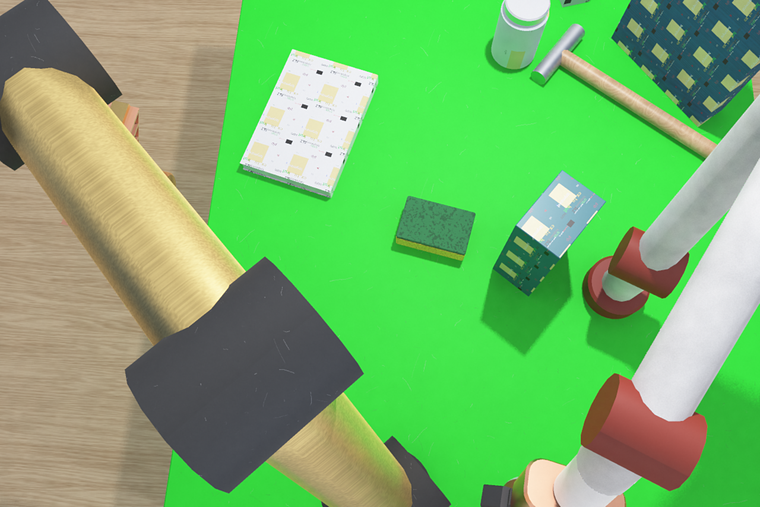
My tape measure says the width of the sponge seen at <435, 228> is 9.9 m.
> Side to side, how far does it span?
That 9.9 m doesn't fit this picture. I'd estimate 9.9 centimetres.
